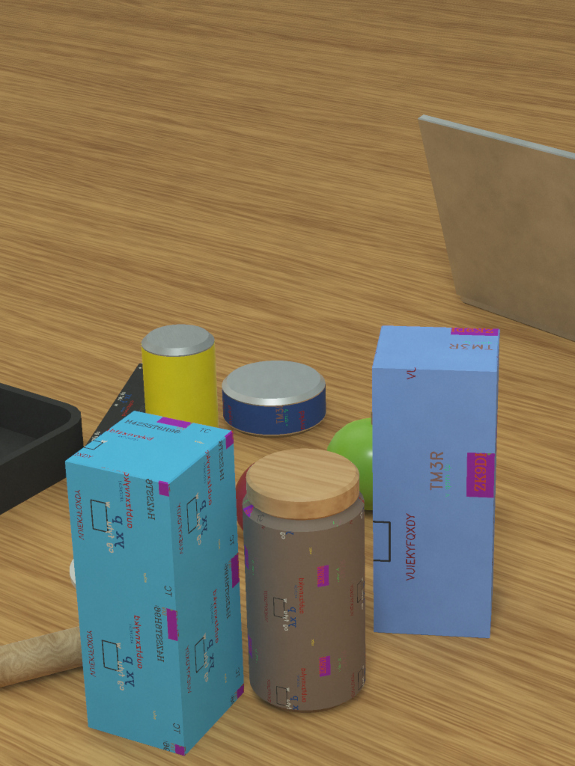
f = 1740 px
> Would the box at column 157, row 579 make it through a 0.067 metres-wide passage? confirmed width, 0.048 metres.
yes
